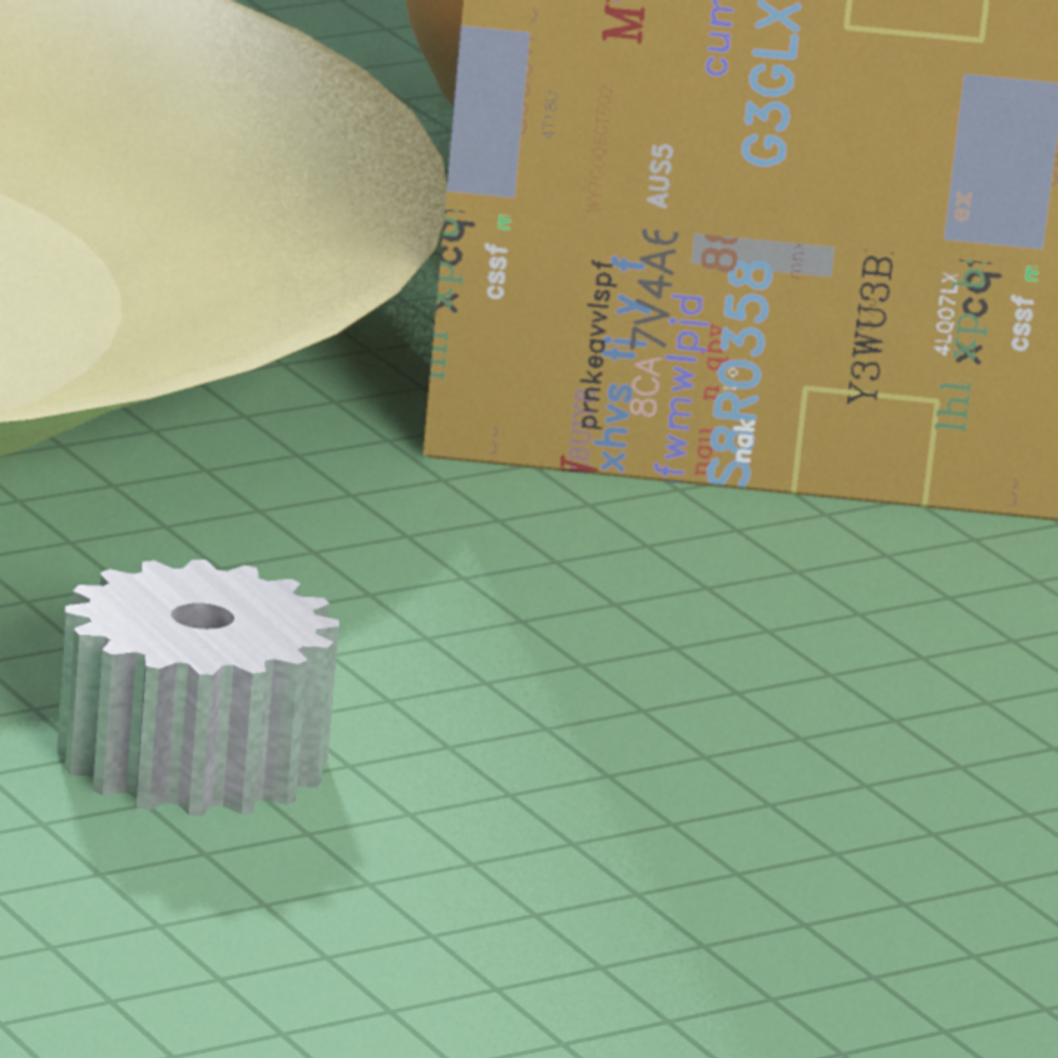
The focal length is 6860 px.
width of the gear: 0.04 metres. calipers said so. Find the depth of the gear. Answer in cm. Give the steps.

Real span = 4.0 cm (given)
Edges: (61, 678), (331, 696)
Apparent span = √((331 − 61)² + (696 − 678)²) = 271 px
Depth = focal length × real span ÷ apparent span = 6860 × 4.0 ÷ 271 = 101.3 cm
